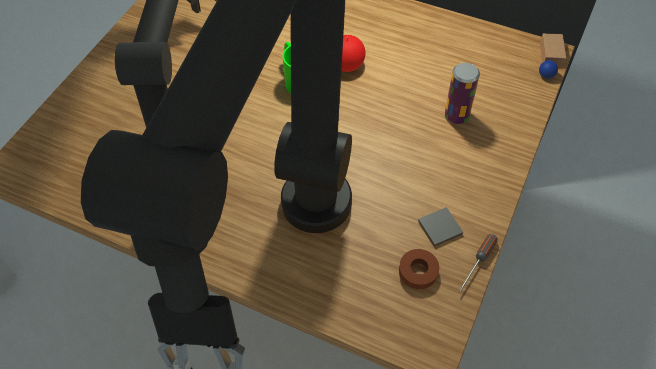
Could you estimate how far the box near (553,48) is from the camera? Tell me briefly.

Roughly 1482 mm from the viewpoint.

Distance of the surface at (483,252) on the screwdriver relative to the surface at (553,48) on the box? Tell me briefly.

~546 mm

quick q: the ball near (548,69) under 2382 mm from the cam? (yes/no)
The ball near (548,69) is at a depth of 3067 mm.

No

